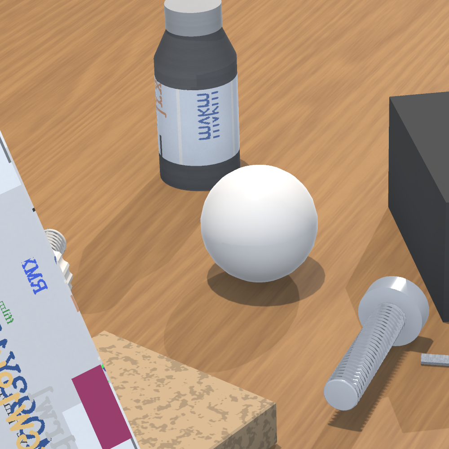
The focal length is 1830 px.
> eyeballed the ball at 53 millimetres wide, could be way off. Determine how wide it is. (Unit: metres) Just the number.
0.056
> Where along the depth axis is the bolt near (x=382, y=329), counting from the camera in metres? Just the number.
0.81
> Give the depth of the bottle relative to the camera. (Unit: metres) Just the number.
0.956
